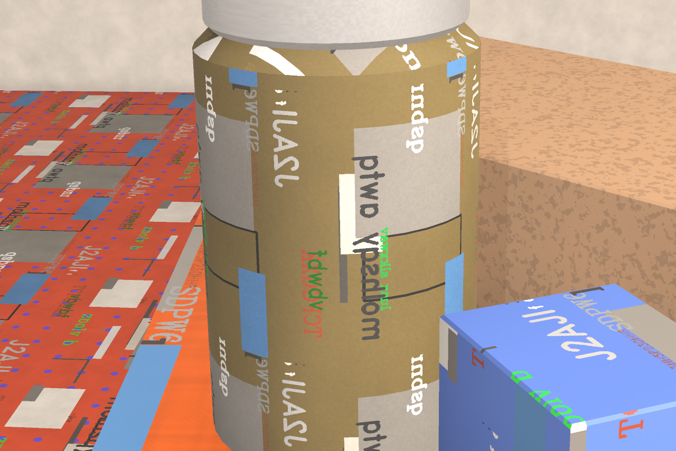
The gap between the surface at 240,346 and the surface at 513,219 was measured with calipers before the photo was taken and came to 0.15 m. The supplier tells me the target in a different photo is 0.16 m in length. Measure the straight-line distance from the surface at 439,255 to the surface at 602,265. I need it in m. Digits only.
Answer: 0.106
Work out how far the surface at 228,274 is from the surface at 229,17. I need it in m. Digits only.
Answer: 0.089
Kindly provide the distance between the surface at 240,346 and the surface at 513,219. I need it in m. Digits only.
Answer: 0.15
